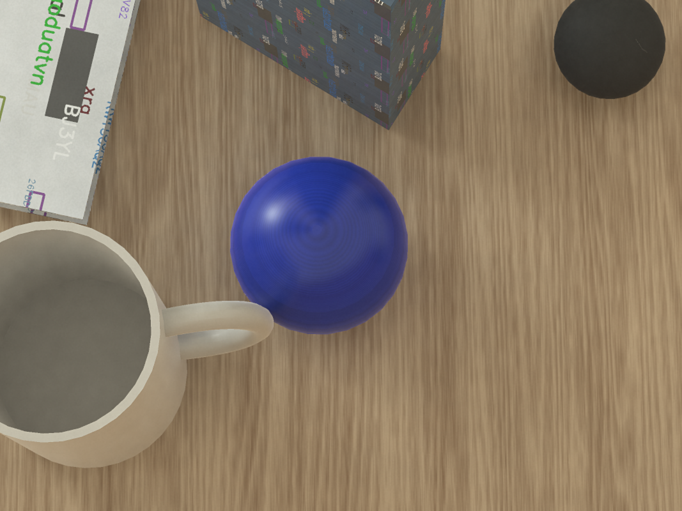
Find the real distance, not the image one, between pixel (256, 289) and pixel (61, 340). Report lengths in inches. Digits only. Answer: 3.6
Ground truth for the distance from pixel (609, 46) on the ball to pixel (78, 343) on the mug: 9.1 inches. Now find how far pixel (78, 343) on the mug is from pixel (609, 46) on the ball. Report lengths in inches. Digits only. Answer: 9.1
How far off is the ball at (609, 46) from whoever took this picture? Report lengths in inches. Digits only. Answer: 34.4
